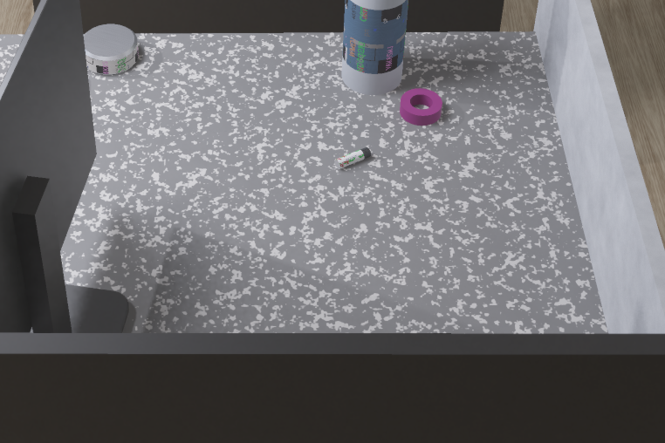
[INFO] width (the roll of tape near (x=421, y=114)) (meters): 0.06
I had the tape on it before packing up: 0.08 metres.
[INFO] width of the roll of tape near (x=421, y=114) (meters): 0.08
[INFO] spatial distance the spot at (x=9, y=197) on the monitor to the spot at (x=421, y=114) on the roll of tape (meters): 0.99
